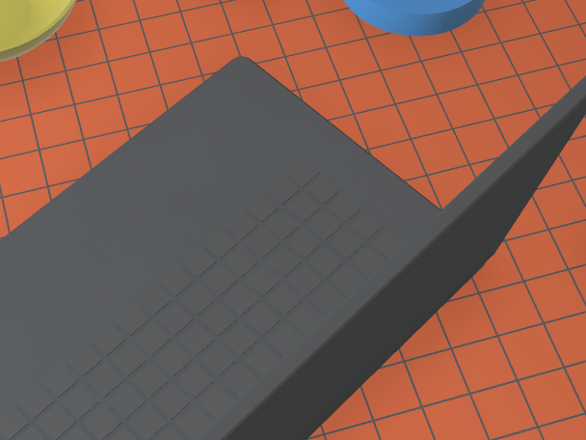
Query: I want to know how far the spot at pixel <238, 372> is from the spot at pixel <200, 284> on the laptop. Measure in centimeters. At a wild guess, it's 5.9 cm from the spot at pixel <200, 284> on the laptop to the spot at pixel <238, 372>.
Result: Approximately 6.5 cm
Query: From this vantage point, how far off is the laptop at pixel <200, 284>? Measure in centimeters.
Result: Approximately 71 cm
